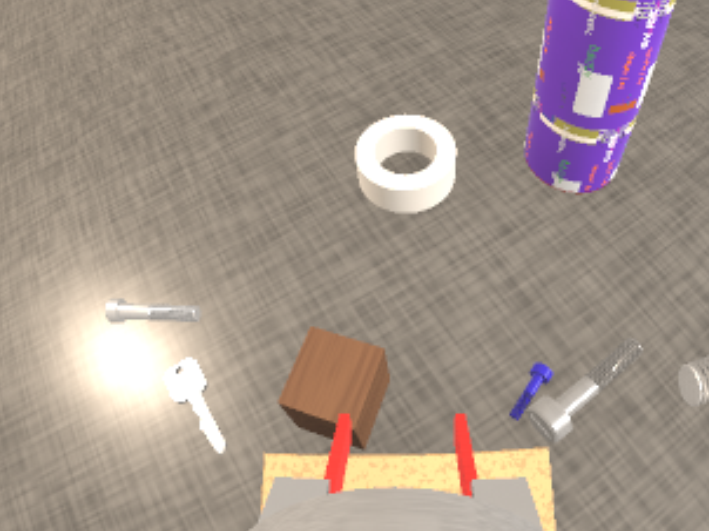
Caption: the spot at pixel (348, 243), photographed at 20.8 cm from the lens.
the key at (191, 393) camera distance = 18.2 cm.
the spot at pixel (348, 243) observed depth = 20.8 cm.
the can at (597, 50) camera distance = 14.8 cm.
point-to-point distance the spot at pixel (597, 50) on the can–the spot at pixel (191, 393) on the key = 16.6 cm.
